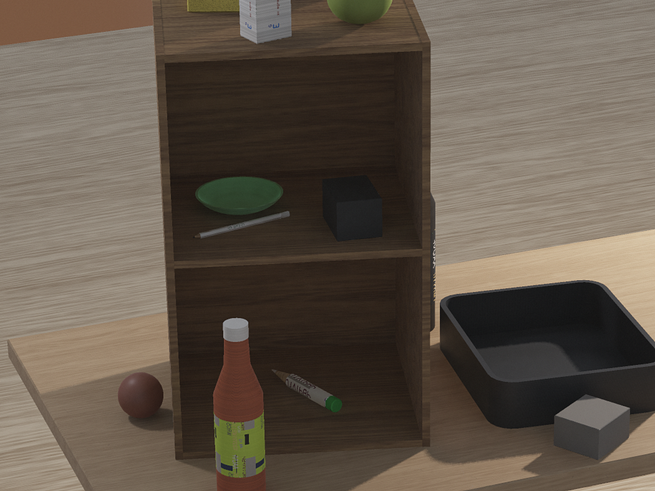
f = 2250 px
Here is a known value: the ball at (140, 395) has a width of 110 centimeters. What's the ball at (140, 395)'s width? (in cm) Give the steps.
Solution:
110 centimeters can't be right, so I'll go by the picture.
Depth: about 291.9 cm
Endpoints: (118, 395), (163, 395)
Size in pixels = 163 - 118 = 45 px
Actual size = depth * size in pixels / focal length = 291.9 * 45 / 2250 = 5.8 cm
